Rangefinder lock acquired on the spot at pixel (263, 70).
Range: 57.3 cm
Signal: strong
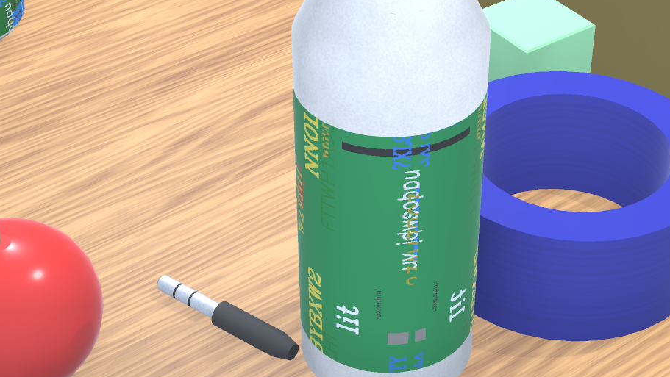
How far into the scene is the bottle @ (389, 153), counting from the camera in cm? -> The depth is 37.8 cm.
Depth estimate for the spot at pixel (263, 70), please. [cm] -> The camera is 57.3 cm from the spot at pixel (263, 70).
